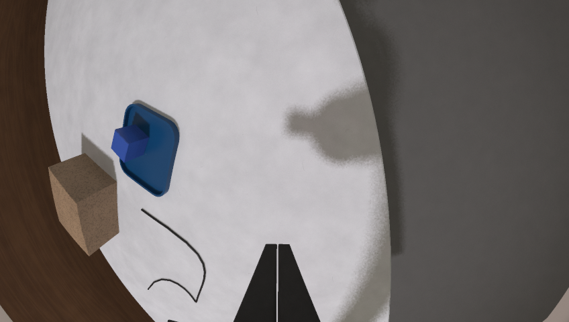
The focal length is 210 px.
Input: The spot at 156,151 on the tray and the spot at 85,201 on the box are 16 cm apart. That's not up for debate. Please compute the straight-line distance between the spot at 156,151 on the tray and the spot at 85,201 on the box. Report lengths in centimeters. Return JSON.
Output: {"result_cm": 16}
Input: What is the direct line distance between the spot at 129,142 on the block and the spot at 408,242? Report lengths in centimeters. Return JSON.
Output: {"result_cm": 126.7}
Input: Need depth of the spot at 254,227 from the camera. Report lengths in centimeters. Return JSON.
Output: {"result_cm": 26.7}
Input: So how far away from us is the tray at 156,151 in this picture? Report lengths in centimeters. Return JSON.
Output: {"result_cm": 25.9}
